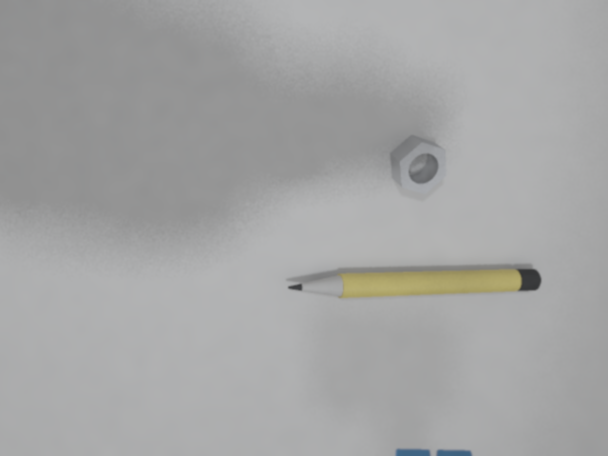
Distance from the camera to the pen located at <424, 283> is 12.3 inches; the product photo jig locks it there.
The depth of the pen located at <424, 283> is 12.3 inches.
